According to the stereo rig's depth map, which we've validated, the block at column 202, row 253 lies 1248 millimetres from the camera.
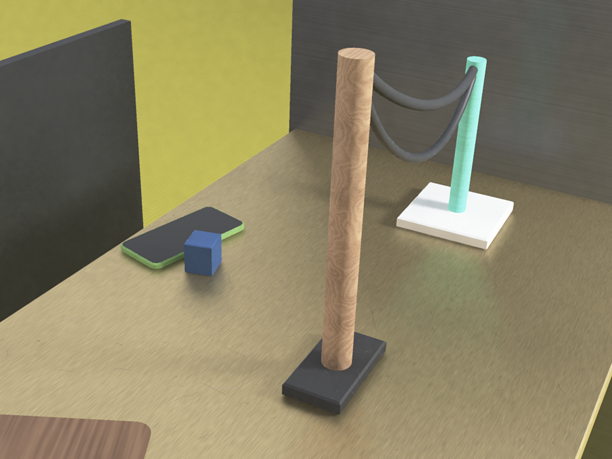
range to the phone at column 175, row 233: 1350 millimetres.
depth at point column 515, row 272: 1305 millimetres.
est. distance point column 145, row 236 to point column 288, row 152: 420 millimetres.
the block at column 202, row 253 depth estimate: 1248 millimetres.
